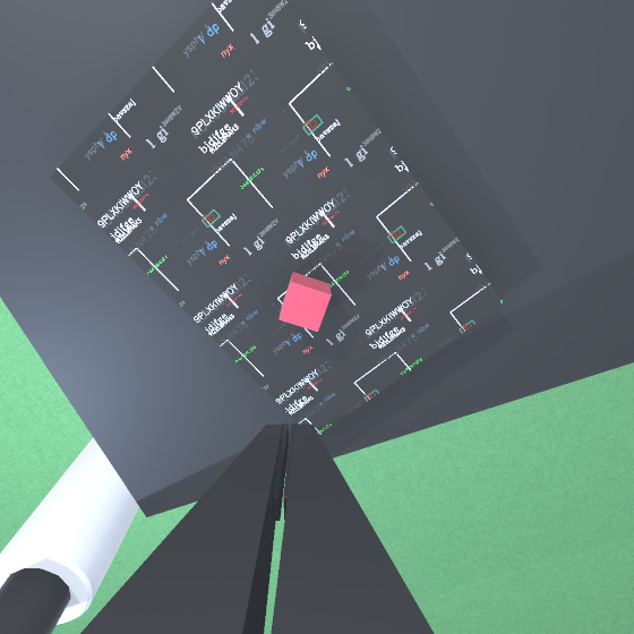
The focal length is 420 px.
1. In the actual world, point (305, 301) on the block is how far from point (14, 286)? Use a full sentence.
In the real scene, point (305, 301) on the block and point (14, 286) are separated by 20.9 cm, point to point.
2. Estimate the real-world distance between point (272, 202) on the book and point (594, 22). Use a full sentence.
Between point (272, 202) on the book and point (594, 22), the distance is 21.5 cm.
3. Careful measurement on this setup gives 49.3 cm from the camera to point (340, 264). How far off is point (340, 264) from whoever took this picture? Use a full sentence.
Point (340, 264) has a depth from the camera of 49.3 cm.
